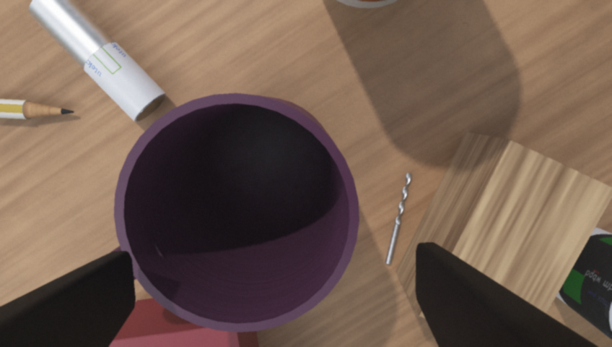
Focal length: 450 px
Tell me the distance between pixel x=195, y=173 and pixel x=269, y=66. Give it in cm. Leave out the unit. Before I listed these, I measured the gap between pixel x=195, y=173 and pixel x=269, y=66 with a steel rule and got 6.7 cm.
6.7
